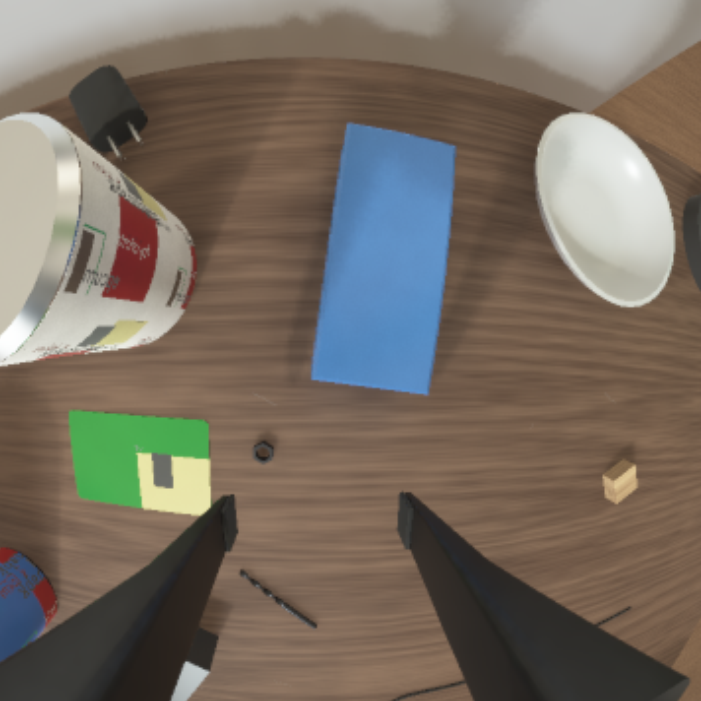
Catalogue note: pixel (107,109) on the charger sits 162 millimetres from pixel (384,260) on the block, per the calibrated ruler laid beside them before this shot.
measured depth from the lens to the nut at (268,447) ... 176 millimetres
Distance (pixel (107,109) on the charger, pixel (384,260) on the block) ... 162 millimetres
